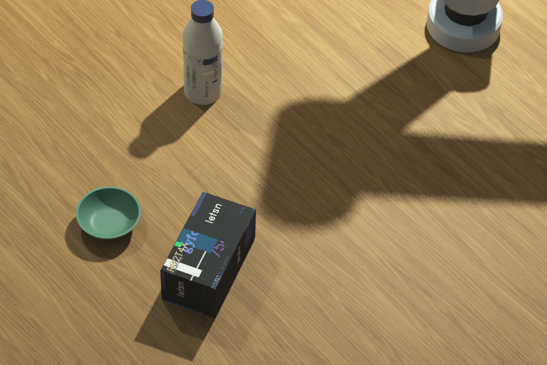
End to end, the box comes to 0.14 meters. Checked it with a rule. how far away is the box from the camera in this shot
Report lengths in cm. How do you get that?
True size = 14.0 cm (from the question)
Opposite edges: (182, 306), (233, 202)
Size in pixels = sqrt((233 - 182)^2 + (306 - 202)^2) = 116 px
Focal length ≈ 1530 px
Depth = focal length * true size / size in pixels = 1530 * 14.0 / 116 = 184.7 cm
